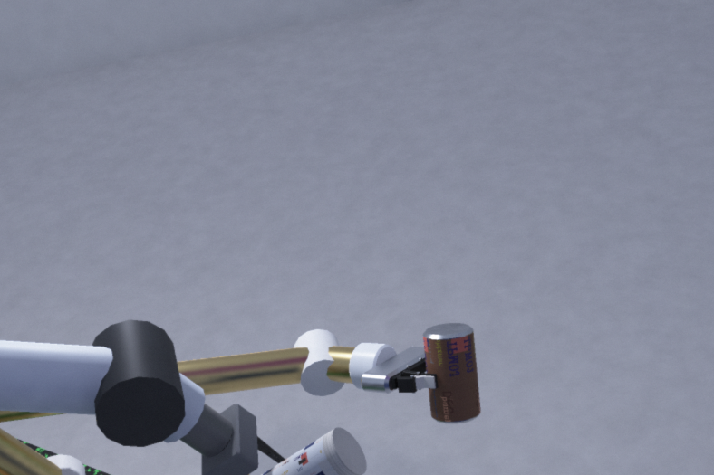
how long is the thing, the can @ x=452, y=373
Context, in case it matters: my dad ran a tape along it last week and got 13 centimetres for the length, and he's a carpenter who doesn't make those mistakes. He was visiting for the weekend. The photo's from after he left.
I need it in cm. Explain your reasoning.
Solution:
Real size ≈ 13.0 cm (your figure)
No estimate is needed, so the answer is 13.0 cm.
